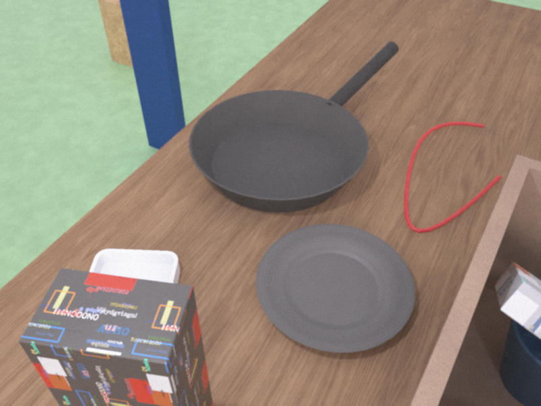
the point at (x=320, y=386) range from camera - 0.488 metres
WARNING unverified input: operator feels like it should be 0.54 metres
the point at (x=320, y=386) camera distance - 0.488 metres
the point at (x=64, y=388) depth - 0.359 metres
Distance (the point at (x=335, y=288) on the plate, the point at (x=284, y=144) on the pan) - 0.261 metres
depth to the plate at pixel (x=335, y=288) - 0.565 metres
